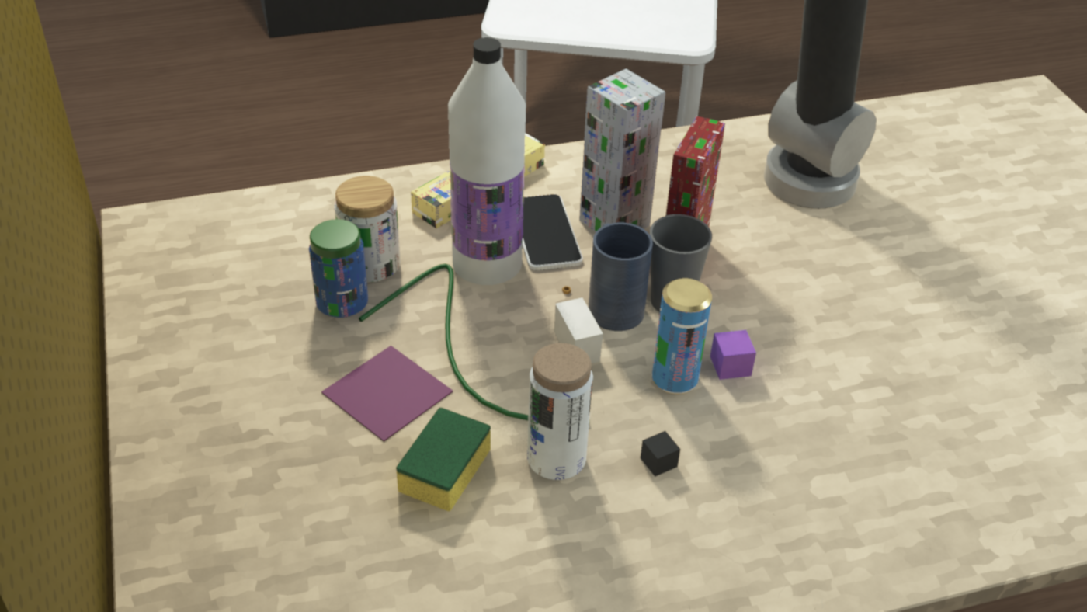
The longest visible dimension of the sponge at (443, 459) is 0.1 m.
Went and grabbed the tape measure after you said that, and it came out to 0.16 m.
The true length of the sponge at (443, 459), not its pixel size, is 0.16 m.
